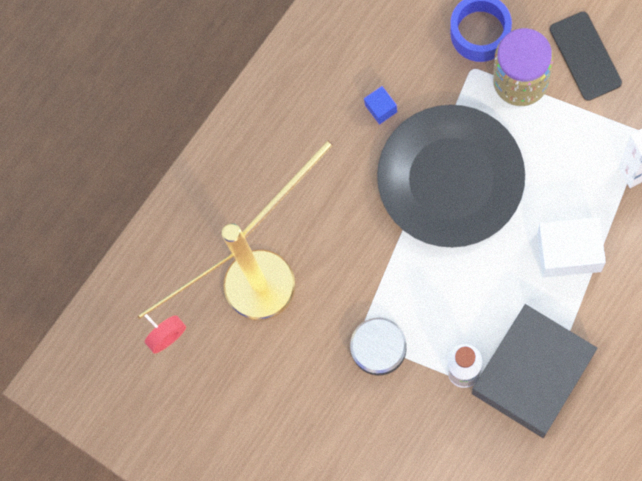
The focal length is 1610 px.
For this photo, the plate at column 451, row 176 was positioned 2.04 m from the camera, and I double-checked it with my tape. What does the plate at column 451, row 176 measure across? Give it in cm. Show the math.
Distance from the camera: about 204.0 cm (your figure)
Edge pixels: (400, 227), (502, 125)
Apparent size = sqrt((502 - 400)^2 + (227 - 125)^2) = 144 px
Physical size = distance from the camera * apparent size / focal length = 204.0 * 144 / 1610 = 18.2 cm
